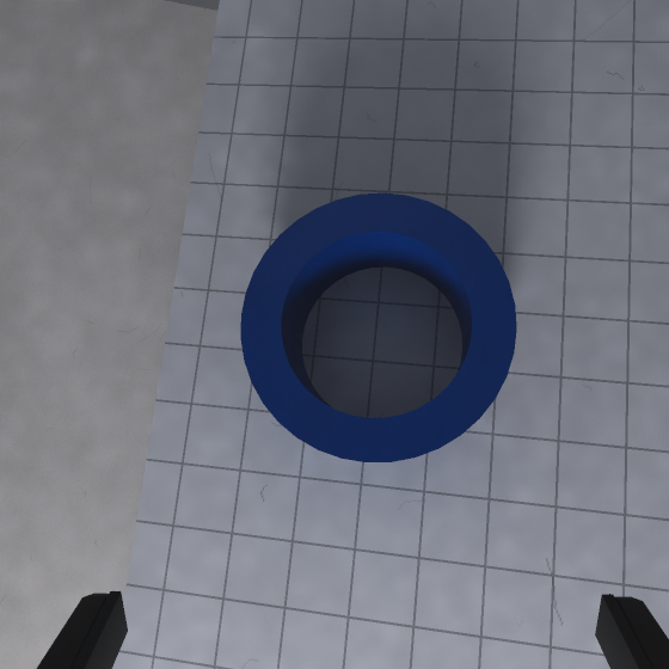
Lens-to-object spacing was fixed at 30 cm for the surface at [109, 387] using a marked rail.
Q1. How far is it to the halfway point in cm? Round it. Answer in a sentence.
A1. That comes to 15 cm.

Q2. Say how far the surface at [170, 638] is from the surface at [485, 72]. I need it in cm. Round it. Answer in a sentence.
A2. I get 31 cm.

